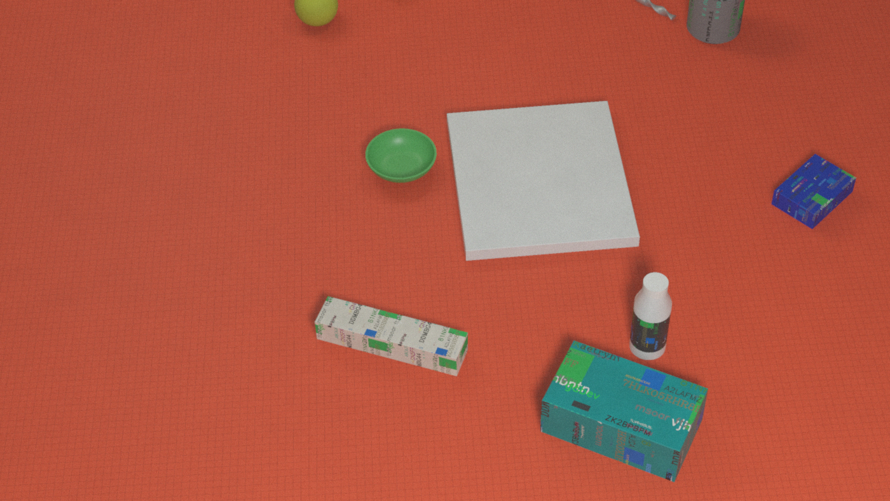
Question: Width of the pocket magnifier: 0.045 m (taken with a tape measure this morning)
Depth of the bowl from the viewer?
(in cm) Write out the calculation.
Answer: True size ≈ 9.7 cm
Edges: (365, 155), (436, 155)
Apparent size = 436 - 365 = 71 px
Focal length ≈ 1550 px
Distance = focal length × true size / apparent size = 1550 × 9.7 / 71 = 211.8 cm
